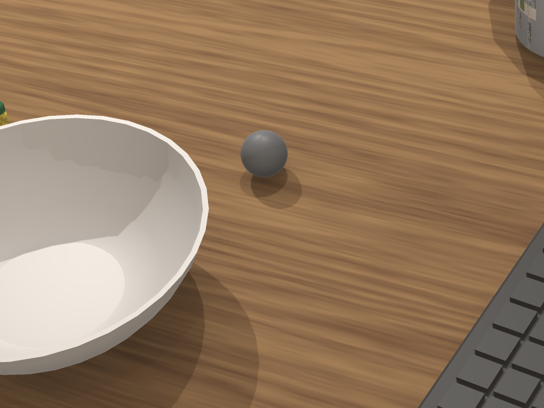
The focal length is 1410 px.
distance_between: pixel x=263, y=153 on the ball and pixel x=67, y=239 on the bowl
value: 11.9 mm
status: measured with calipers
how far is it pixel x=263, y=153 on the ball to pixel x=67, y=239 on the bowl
That 11.9 mm doesn't fit this picture. I'd estimate 11.9 centimeters.
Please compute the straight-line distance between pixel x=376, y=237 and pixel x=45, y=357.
The distance is about 19.8 centimeters.
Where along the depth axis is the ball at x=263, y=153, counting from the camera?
Looks like 78.2 centimeters.
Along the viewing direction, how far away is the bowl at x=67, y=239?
I'd estimate 77.5 centimeters.
